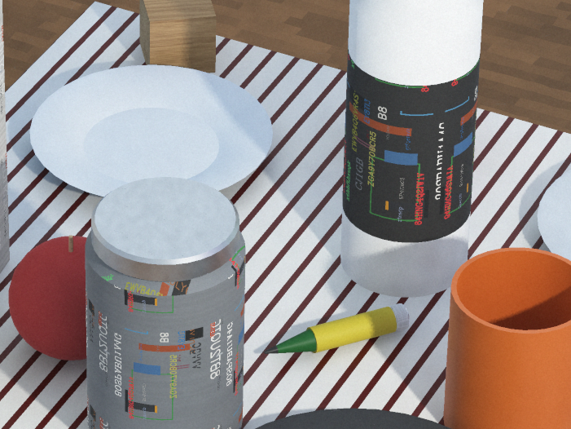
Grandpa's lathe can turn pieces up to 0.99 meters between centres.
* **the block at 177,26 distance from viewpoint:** 2.32 meters.
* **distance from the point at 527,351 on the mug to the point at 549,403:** 0.04 meters.
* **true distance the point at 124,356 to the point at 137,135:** 0.33 meters.
